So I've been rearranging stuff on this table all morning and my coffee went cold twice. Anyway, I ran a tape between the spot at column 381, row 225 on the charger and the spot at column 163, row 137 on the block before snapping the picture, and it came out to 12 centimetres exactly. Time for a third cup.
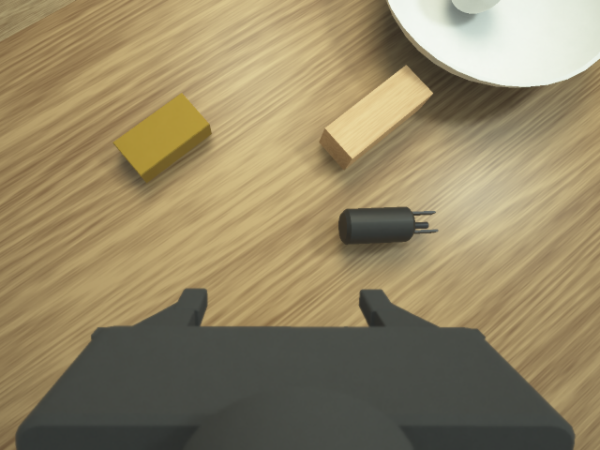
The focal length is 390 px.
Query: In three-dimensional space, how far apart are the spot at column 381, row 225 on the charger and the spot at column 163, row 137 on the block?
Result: 12 centimetres.
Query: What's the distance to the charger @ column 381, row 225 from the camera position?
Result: 19.3 centimetres.
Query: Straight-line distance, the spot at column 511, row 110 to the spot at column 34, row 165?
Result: 27.5 centimetres.
